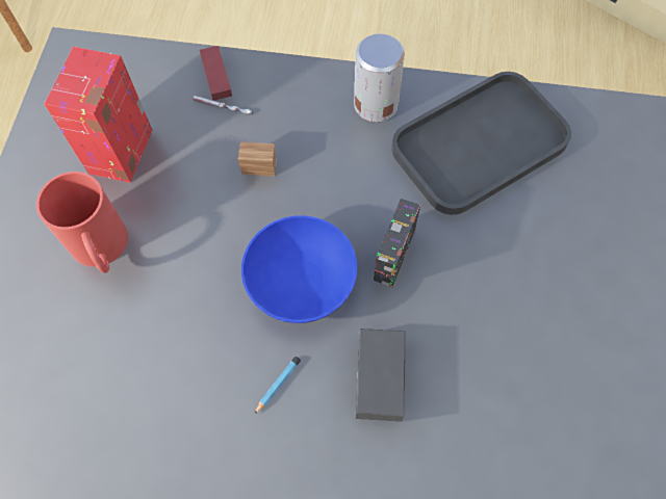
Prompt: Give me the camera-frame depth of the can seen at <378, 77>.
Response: 94.3 cm.

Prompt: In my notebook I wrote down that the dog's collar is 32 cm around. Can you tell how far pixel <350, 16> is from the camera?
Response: 218.8 cm.

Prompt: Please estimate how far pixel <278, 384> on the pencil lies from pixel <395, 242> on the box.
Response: 22.8 cm.

